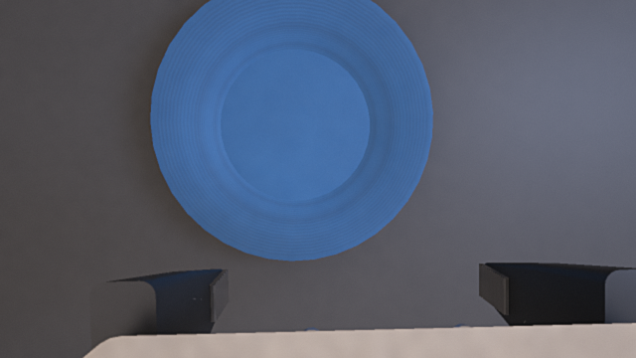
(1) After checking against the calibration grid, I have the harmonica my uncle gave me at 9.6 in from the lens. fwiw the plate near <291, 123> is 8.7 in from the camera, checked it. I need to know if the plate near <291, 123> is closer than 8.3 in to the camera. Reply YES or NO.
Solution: NO
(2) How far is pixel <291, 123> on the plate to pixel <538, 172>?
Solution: 7.2 in
